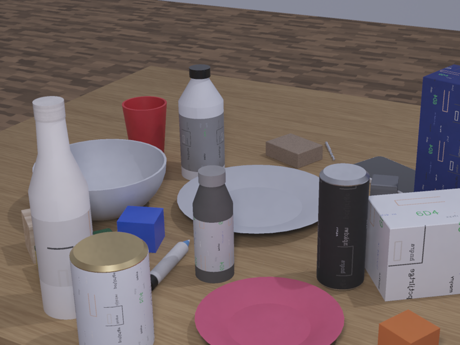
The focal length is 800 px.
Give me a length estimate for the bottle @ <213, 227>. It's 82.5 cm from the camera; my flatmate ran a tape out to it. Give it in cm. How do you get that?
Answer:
Distance ~ 82.5 cm (your figure)
Edge pixels: (211, 165), (215, 283)
Size in the image = sqrt((215 - 211)**2 + (283 - 165)**2) = 118 px
Actual size = distance * size in the image / focal length = 82.5 * 118 / 800 = 12.2 cm
